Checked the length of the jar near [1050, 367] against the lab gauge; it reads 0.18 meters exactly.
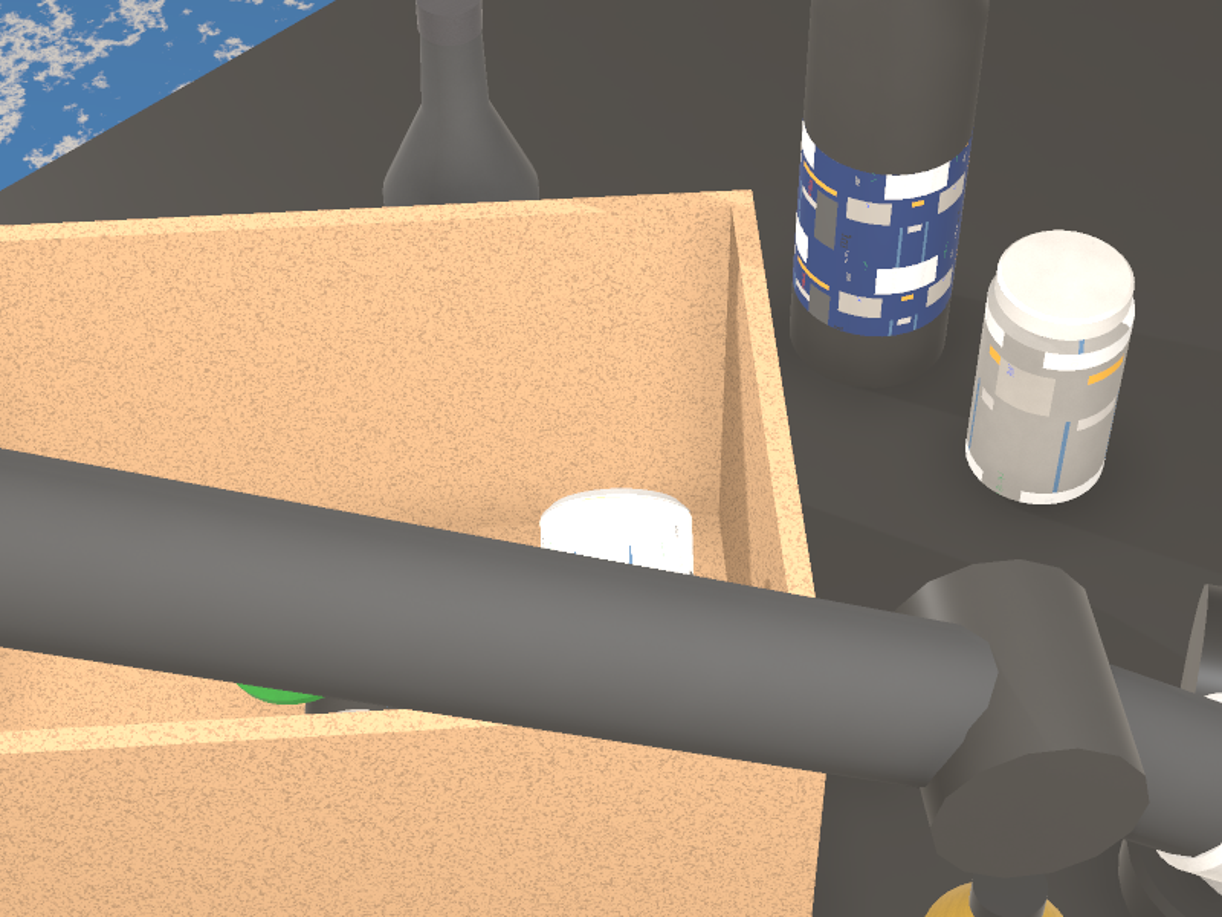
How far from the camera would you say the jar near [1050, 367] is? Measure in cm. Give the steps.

Physical size ≈ 18.0 cm (your figure)
Edges: (1021, 502), (1075, 232)
Size in pixels = √((1075 − 1021)² + (502 − 232)²) = 275 px
Focal length ≈ 2520 px
Depth = focal length × physical size ÷ size in pixels = 2520 × 18.0 ÷ 275 = 164.9 cm
